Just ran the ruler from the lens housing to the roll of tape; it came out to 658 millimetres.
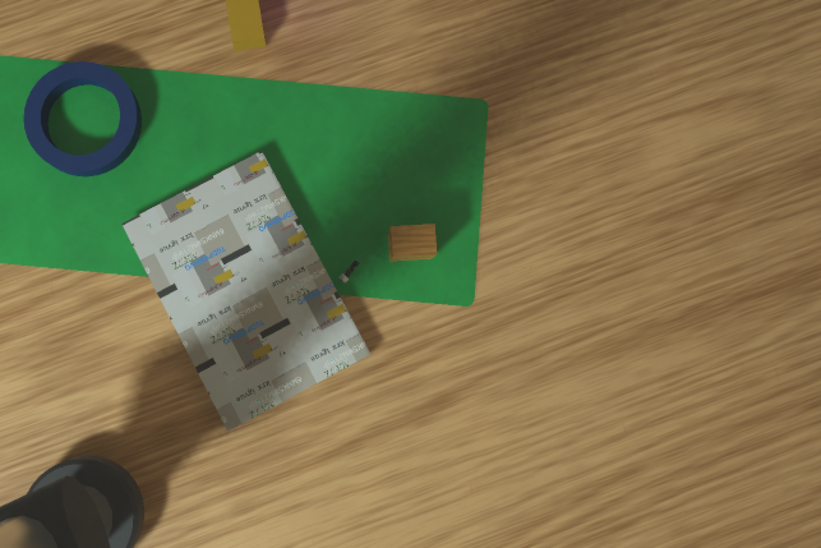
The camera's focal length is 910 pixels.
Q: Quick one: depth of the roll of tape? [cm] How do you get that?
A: Distance ≈ 65.8 cm (given)
So the depth is 65.8 cm.
